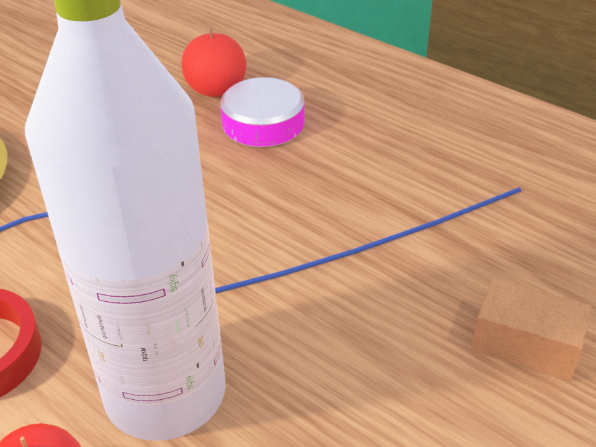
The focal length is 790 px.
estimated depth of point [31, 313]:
0.59 metres
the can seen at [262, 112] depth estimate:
0.77 metres
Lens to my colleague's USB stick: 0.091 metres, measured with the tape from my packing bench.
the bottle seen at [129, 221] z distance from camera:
0.41 metres
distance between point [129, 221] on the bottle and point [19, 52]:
0.62 metres
